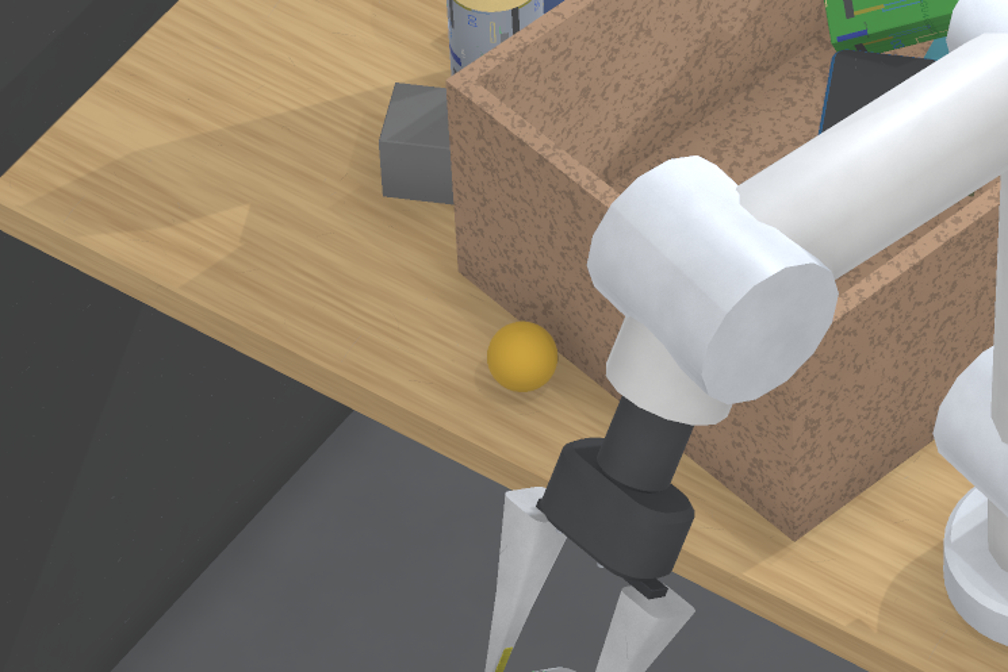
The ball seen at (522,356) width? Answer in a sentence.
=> In reality, the ball seen at (522,356) is 0.04 m wide.
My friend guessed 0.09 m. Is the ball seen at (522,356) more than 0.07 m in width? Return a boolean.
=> False
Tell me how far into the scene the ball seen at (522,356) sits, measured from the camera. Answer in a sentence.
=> The distance between the lens and the ball seen at (522,356) is 4.12 m.
